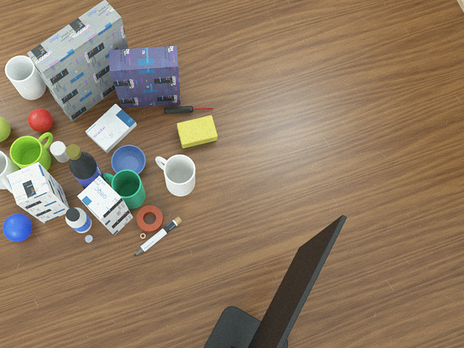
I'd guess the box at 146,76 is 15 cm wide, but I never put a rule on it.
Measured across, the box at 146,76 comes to 16 cm.
